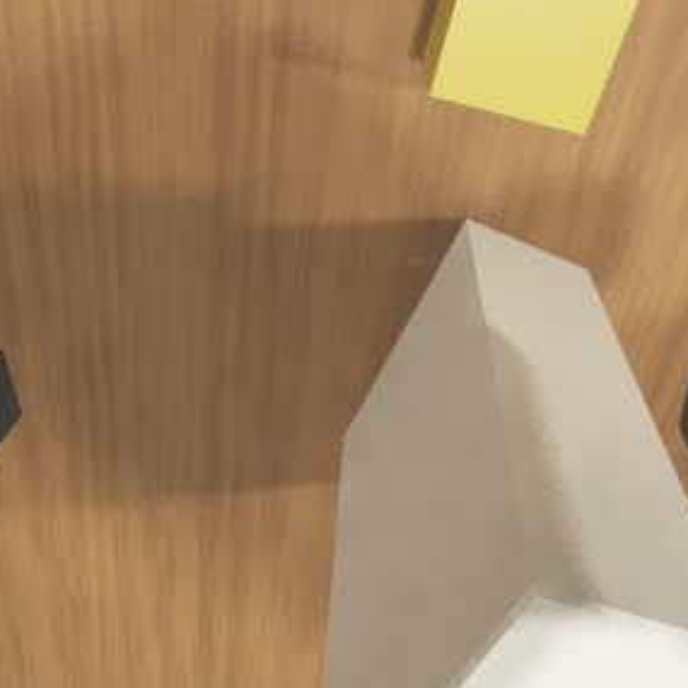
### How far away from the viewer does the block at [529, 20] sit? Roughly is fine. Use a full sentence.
The z-distance from the camera to the block at [529, 20] is 11 centimetres.

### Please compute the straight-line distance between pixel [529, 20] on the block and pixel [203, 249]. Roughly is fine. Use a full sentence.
The segment joining pixel [529, 20] on the block and pixel [203, 249] has a length of 9 centimetres.

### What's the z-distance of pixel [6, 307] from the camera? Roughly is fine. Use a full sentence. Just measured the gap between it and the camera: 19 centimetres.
The range from the camera to pixel [6, 307] is 19 centimetres.

